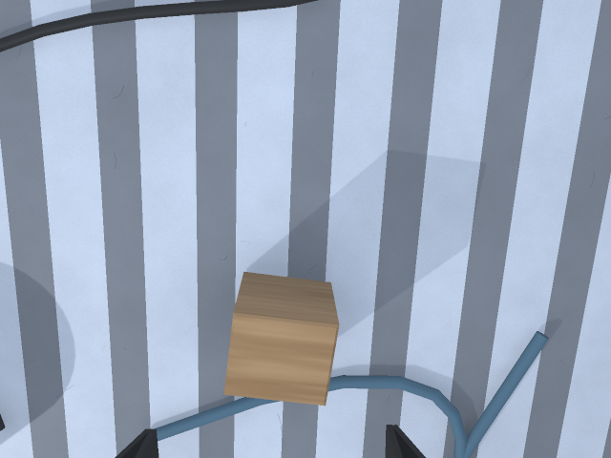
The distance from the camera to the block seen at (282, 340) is 229 millimeters.
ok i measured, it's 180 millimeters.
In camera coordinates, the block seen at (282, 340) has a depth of 180 millimeters.
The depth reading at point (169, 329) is 223 millimeters.
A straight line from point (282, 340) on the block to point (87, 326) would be 91 millimeters long.
